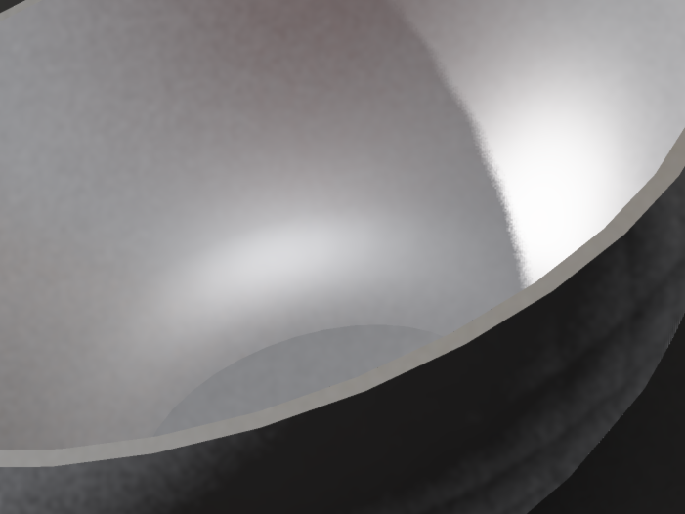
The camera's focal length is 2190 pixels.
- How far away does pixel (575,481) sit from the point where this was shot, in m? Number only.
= 0.303
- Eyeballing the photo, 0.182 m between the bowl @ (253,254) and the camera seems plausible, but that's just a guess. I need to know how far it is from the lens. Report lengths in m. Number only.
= 0.354
